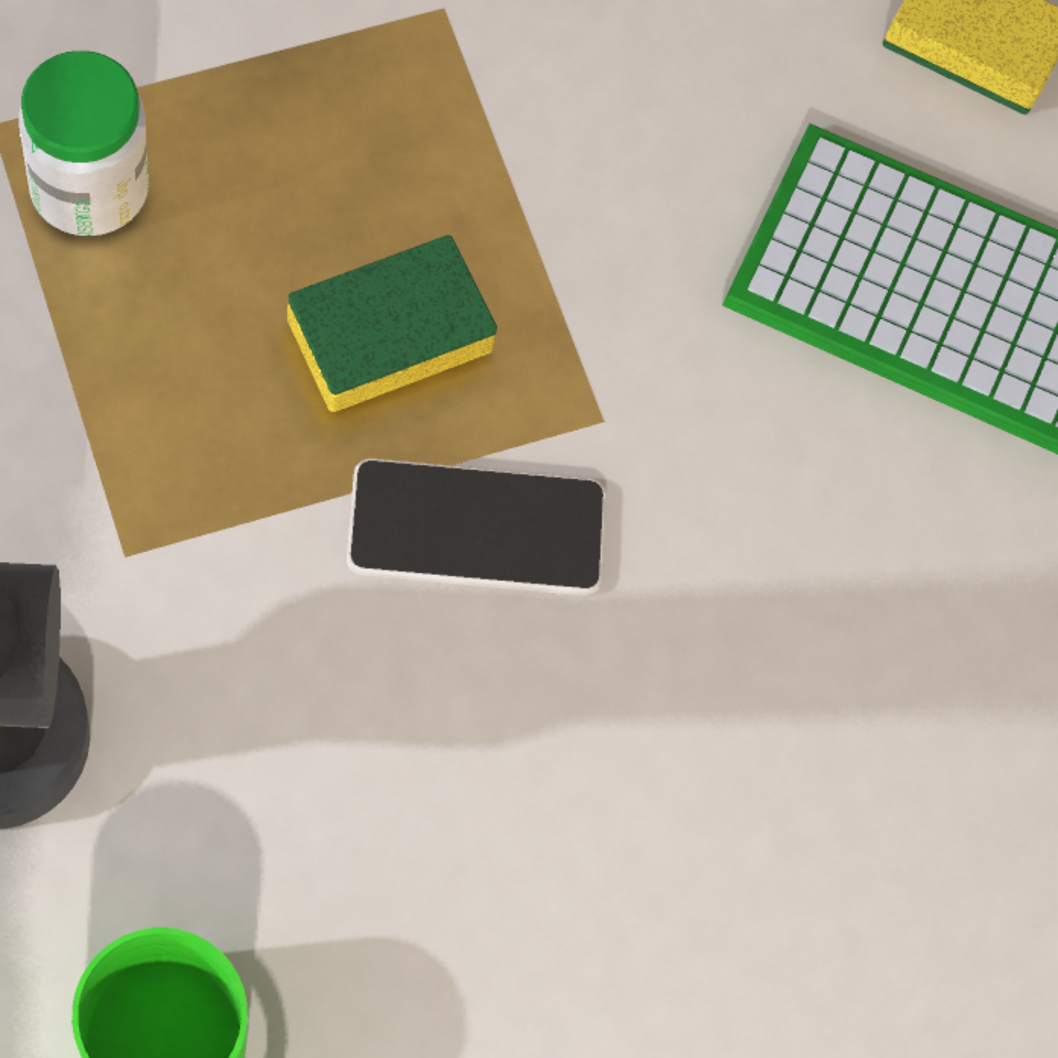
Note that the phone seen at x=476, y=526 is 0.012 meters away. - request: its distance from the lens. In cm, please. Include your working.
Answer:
0.012 meters can't be right, so I'll go by the picture.
Physical size ≈ 6.8 cm
Endpoints: (472, 583), (483, 468)
Apparent size = √((483 − 472)² + (583 − 468)²) = 116 px
Focal length ≈ 2400 px
Distance from the camera = focal length × physical size / apparent size = 2400 × 6.8 / 116 = 140.7 cm
